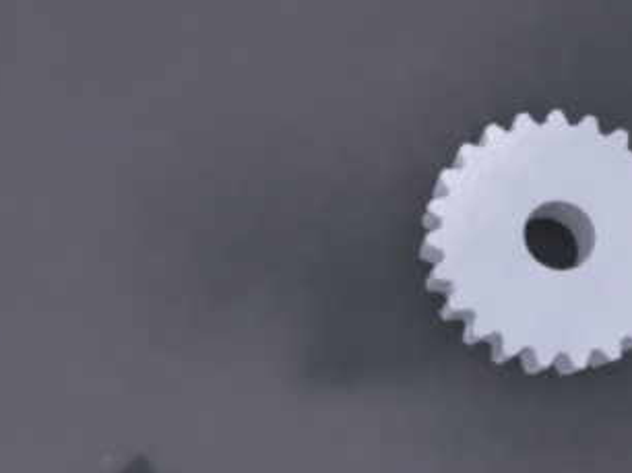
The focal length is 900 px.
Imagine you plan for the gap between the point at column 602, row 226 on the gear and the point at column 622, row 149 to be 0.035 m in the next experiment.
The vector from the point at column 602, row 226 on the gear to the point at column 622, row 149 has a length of 0.014 m.
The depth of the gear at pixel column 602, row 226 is 0.15 m.
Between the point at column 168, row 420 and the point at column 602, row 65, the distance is 0.102 m.
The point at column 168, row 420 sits 0.153 m from the camera.
